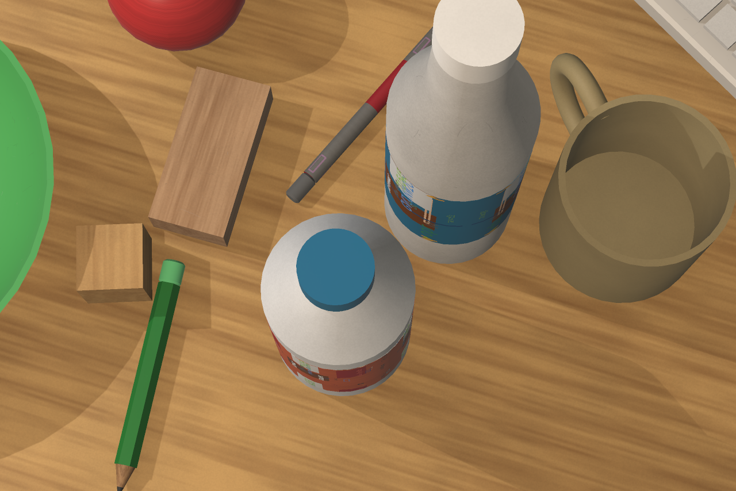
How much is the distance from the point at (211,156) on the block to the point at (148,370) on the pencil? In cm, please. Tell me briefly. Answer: My estimate is 10.3 cm.
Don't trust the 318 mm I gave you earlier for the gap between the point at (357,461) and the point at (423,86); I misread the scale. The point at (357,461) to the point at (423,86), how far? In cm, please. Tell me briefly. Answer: They're about 21.4 cm apart.
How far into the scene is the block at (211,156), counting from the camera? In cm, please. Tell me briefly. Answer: About 72 cm from the camera.
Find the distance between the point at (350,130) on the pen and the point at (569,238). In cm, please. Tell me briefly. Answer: Somewhere around 12.7 cm.
